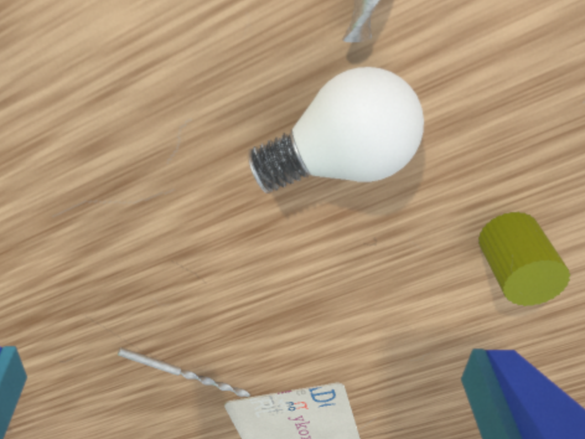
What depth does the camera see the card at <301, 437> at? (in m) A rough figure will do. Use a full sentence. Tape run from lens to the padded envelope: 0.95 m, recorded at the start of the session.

Seen from the camera, the card at <301, 437> lies at a depth of 0.26 m.

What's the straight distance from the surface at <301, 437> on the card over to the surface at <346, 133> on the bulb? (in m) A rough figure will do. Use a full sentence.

The Euclidean distance from the surface at <301, 437> on the card to the surface at <346, 133> on the bulb measures 0.18 m.

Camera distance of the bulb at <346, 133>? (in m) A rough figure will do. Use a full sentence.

Seen from the camera, the bulb at <346, 133> lies at a depth of 0.13 m.

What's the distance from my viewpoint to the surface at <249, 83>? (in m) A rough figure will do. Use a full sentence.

The distance between the lens and the surface at <249, 83> is 0.15 m.

